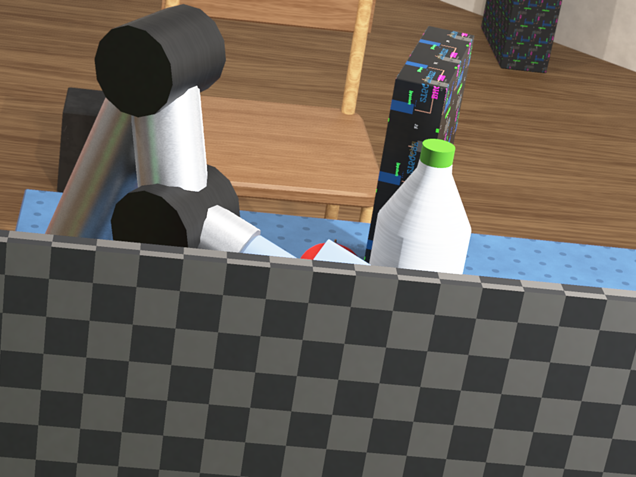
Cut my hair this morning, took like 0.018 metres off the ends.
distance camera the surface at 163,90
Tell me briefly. In camera coordinates, the surface at 163,90 has a depth of 1.33 metres.
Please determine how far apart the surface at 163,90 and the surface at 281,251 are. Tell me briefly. The surface at 163,90 and the surface at 281,251 are 0.17 metres apart.
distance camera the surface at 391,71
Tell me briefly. The camera sees the surface at 391,71 at a depth of 4.83 metres.
